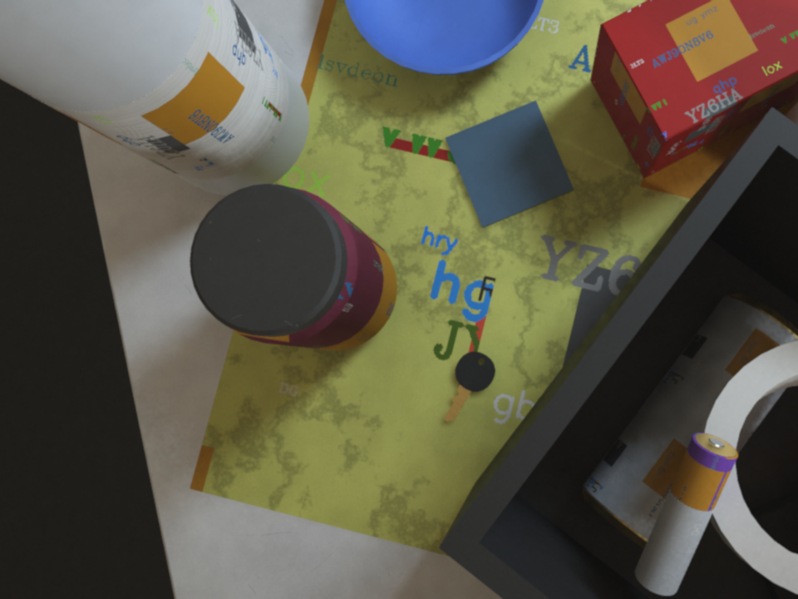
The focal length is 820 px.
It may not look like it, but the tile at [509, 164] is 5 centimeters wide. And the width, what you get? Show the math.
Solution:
True size ≈ 5.0 cm, as given
No estimate is needed, so the answer is 5.0 cm.
